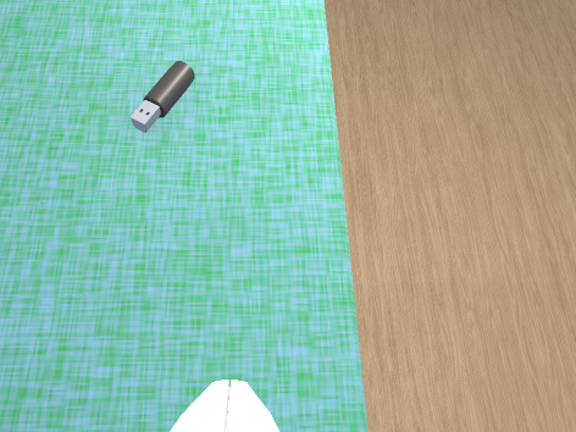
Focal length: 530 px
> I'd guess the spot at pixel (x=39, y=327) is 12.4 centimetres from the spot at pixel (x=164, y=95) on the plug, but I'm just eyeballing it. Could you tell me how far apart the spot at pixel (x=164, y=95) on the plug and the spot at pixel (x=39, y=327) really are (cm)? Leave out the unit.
11.5
